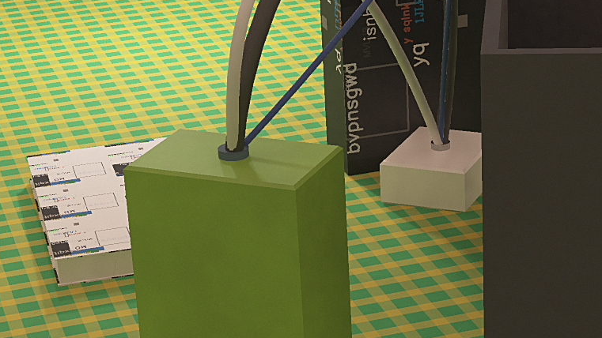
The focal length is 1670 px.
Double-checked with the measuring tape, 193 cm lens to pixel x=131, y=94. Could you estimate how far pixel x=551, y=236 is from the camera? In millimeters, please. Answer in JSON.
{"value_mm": 1156}
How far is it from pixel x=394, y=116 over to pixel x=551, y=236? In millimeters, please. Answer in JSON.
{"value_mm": 508}
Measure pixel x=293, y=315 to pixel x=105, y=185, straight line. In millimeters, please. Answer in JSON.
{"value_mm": 479}
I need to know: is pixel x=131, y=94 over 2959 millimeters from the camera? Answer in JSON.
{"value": false}
